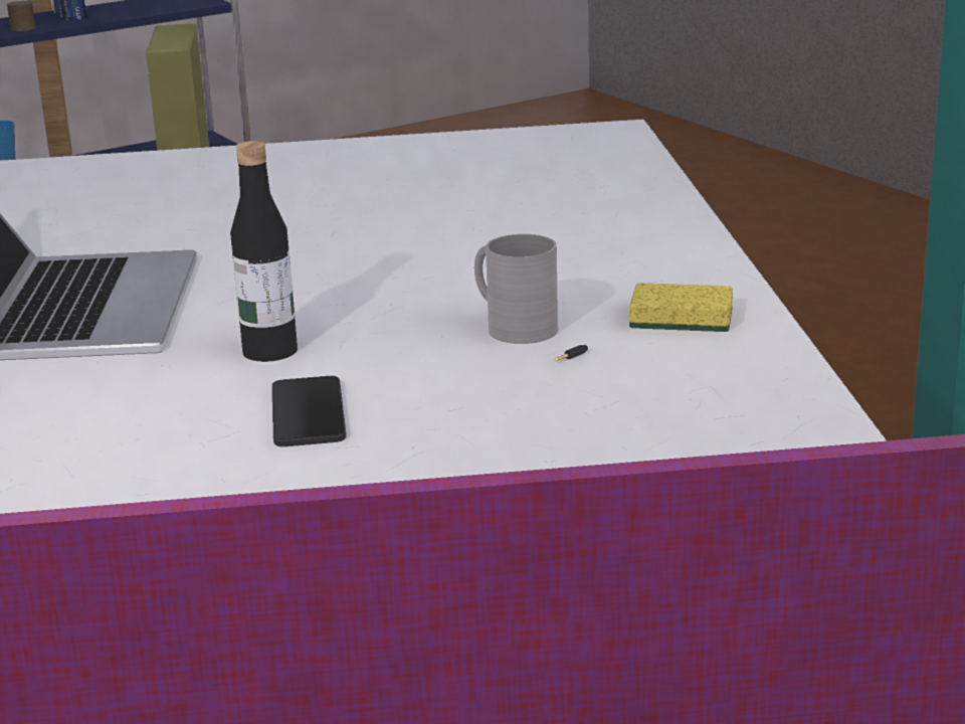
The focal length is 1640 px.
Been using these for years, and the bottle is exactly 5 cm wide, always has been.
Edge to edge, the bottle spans 5 cm.
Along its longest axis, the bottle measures 20 cm.
